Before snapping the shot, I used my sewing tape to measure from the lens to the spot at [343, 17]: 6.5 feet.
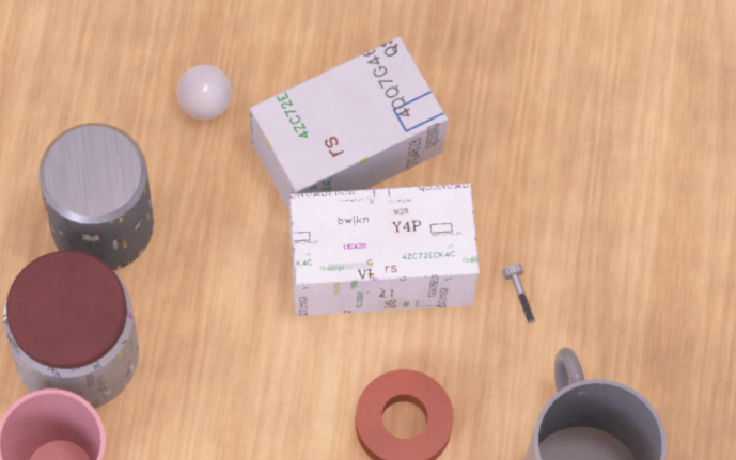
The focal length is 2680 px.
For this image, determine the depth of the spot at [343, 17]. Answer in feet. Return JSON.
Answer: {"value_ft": 6.5}
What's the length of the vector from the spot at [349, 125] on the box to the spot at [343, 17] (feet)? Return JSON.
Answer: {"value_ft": 0.4}
